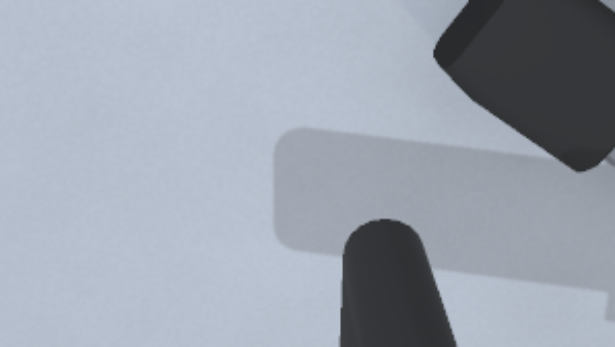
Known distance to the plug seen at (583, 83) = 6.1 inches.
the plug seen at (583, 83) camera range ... 6.1 inches
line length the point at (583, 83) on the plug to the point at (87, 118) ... 3.4 inches
